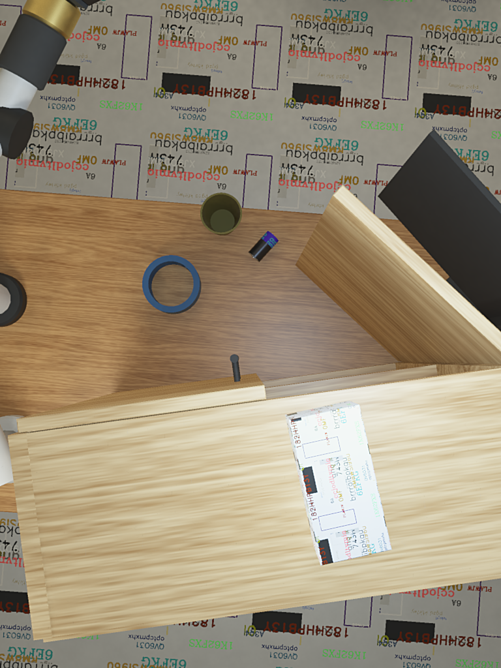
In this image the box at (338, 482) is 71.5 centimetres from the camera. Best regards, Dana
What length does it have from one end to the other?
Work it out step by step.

Depth = 71.5 cm (as stated)
Endpoints: (321, 407), (354, 557)
Span in the image = √((354 - 321)² + (557 - 407)²) = 154 px
Focal length ≈ 790 px
Actual span = depth · span in the image / focal length = 71.5 · 154 / 790 = 13.9 cm
